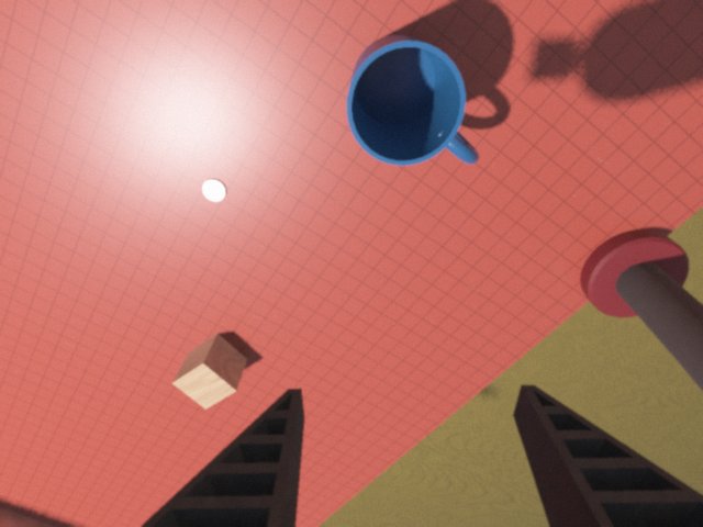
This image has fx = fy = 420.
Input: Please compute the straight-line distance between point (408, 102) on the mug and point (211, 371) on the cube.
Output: About 321 mm
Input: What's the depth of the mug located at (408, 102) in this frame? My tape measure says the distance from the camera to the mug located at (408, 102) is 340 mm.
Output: 340 mm
